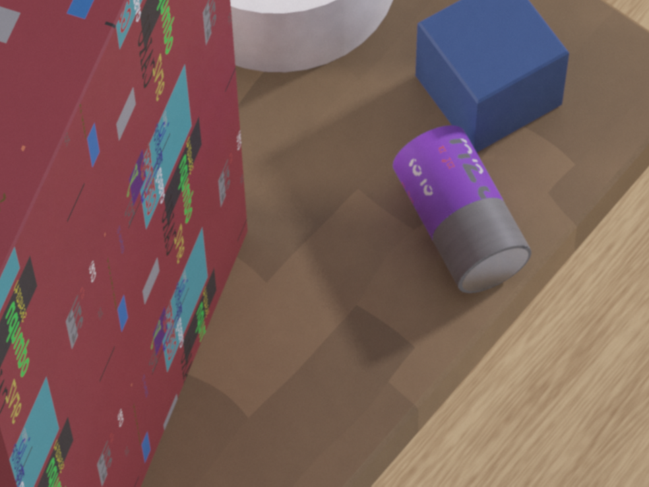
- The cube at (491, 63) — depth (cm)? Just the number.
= 112.2
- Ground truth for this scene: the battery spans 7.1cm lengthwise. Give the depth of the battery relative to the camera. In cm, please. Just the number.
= 115.6
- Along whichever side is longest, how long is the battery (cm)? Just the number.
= 7.1
